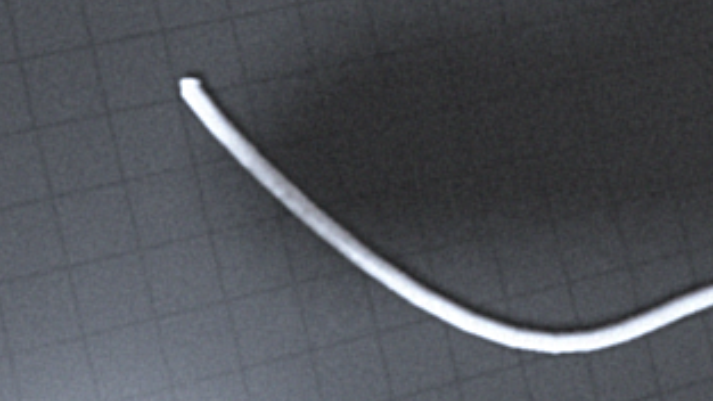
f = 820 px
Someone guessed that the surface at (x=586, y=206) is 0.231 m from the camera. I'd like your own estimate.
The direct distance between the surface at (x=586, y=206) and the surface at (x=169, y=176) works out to 0.093 m.
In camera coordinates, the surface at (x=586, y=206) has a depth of 0.185 m.
